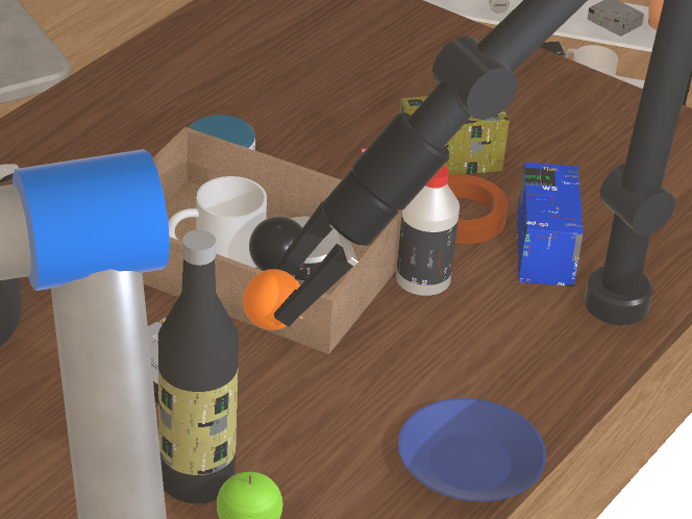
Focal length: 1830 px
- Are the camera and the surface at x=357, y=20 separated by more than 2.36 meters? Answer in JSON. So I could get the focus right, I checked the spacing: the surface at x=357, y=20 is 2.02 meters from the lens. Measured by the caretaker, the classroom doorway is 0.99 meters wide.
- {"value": false}
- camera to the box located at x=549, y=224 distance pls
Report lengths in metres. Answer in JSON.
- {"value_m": 1.65}
